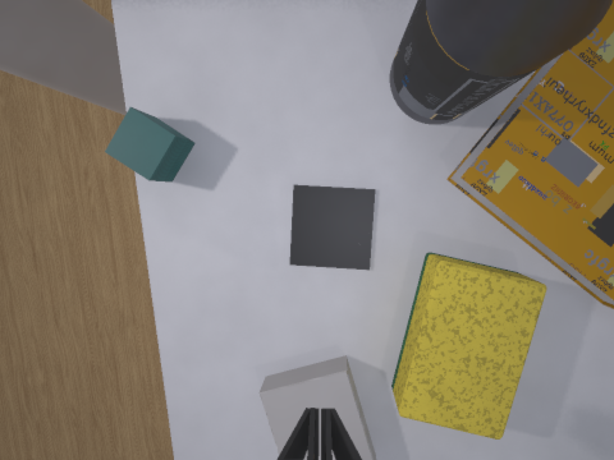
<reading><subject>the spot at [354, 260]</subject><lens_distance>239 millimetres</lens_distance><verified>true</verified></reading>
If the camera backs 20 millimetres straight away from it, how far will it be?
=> 259 millimetres.
